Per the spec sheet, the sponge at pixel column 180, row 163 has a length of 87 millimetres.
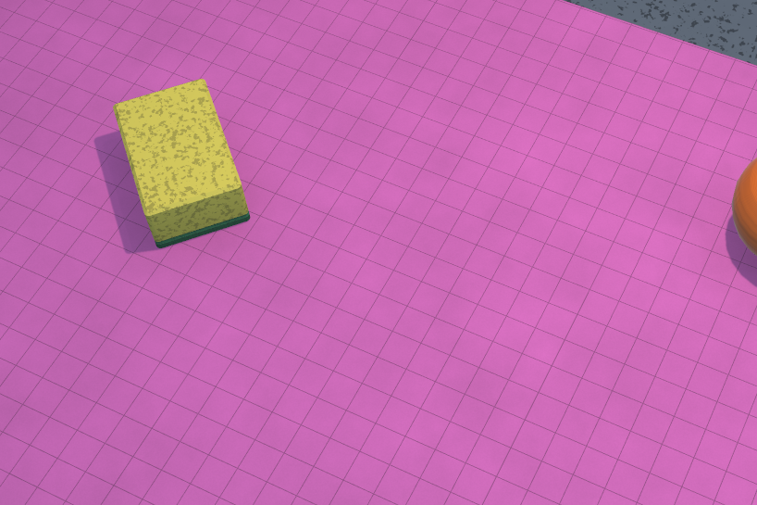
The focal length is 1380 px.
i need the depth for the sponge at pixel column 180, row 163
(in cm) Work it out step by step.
Real size ≈ 8.7 cm, as given
Edge pixels: (158, 91), (204, 235)
Size in the image = sqrt((204 - 158)^2 + (235 - 91)^2) = 151 px
Depth = focal length * real size / size in the image = 1380 * 8.7 / 151 = 79.5 cm
